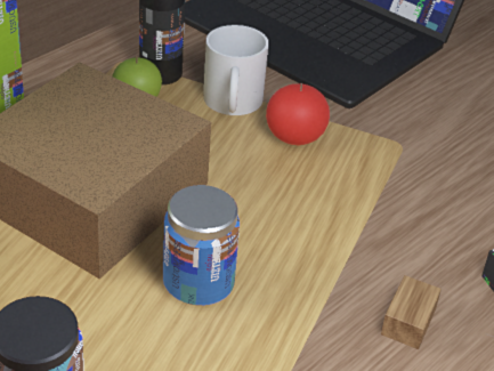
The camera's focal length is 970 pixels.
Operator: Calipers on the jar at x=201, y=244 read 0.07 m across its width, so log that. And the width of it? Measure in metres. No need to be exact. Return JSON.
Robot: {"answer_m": 0.07}
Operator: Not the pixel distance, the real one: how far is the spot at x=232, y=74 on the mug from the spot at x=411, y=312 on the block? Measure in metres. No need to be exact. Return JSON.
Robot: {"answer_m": 0.37}
